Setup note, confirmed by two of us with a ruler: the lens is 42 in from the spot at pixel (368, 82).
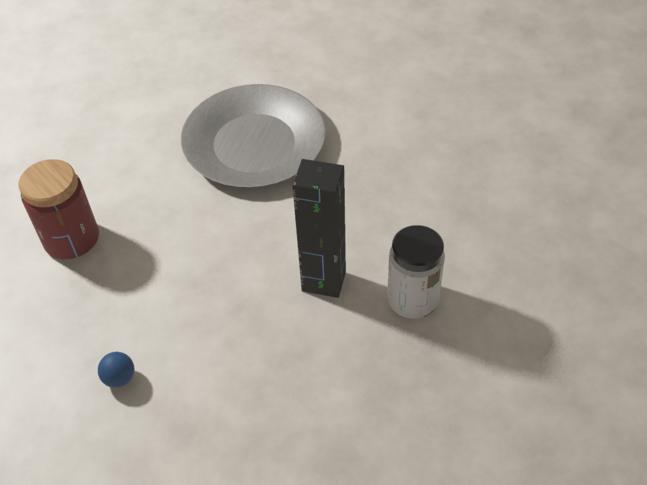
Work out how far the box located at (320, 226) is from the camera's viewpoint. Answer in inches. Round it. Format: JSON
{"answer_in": 31}

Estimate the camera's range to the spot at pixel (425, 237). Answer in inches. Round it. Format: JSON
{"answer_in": 32}

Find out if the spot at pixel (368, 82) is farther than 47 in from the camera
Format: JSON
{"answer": false}

